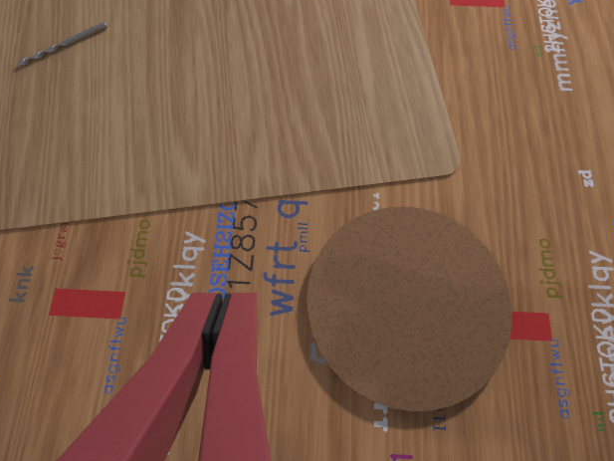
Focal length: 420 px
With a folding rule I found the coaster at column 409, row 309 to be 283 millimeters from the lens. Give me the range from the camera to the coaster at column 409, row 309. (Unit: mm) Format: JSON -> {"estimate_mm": 283}
